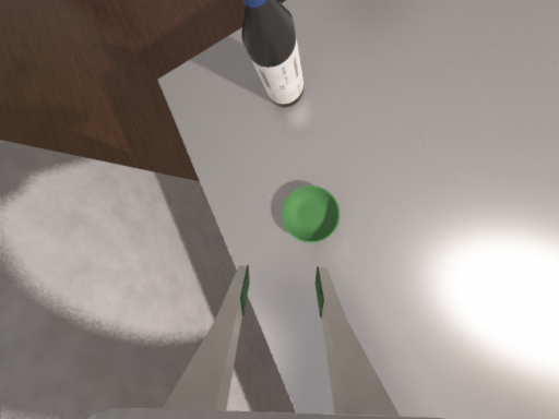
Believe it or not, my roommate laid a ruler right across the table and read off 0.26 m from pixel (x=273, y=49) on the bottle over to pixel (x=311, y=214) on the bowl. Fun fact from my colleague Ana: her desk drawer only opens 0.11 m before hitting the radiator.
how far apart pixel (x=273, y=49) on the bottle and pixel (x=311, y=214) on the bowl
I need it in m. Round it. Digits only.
0.26
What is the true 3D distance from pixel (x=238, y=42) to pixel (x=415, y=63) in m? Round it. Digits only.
0.33
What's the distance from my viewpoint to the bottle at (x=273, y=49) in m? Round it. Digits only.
0.29
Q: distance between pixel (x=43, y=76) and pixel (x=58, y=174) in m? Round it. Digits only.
1.74
